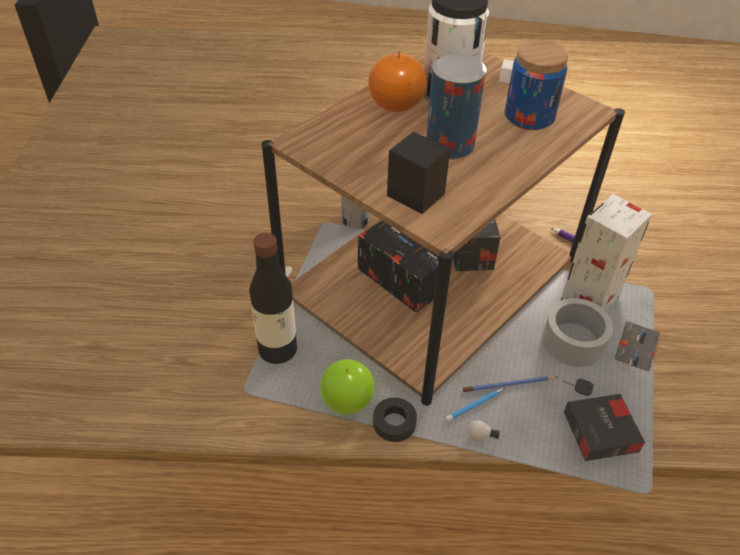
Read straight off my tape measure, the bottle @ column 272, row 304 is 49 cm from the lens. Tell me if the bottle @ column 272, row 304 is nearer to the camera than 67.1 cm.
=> yes
